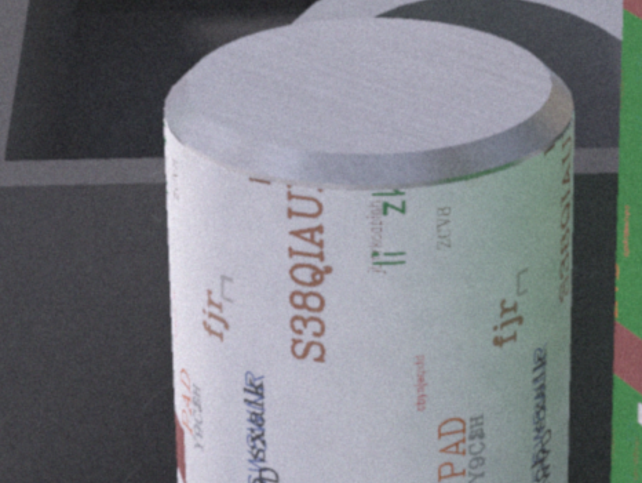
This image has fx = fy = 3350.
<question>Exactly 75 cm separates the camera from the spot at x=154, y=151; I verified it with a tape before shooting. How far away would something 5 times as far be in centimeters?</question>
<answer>375 cm</answer>
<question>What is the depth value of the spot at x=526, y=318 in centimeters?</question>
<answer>about 52.5 cm</answer>
